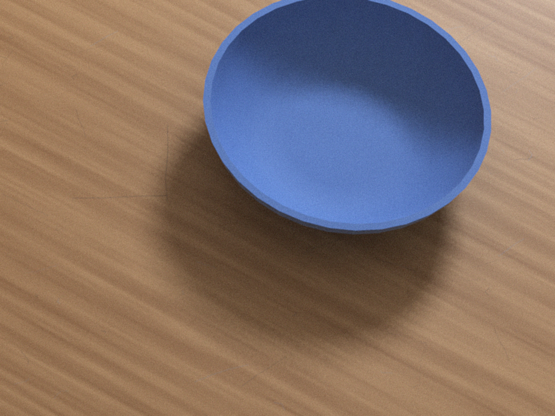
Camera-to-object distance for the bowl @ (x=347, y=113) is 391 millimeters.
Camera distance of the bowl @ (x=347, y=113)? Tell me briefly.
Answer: The bowl @ (x=347, y=113) has a depth from the camera of 391 millimeters.
